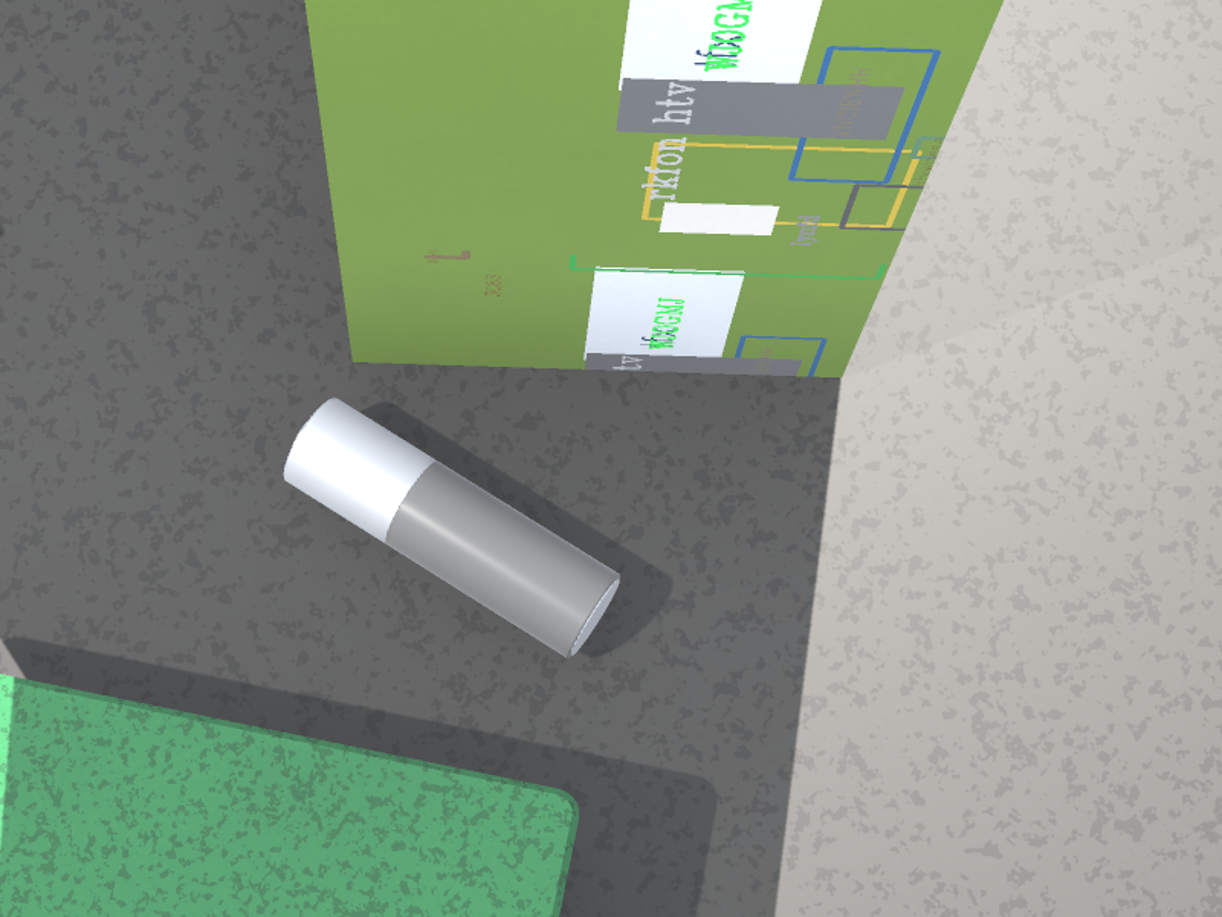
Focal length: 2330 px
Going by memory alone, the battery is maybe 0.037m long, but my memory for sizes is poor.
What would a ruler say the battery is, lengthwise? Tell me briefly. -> My estimate is 0.051m.
